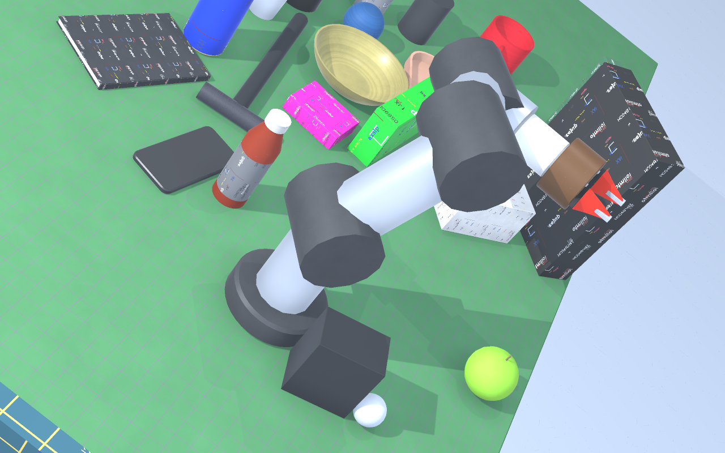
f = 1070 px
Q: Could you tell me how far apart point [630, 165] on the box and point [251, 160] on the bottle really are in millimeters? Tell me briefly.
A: Estimated: 549 millimetres.
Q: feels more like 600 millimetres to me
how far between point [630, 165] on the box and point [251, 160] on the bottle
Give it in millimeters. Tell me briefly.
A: 549 millimetres
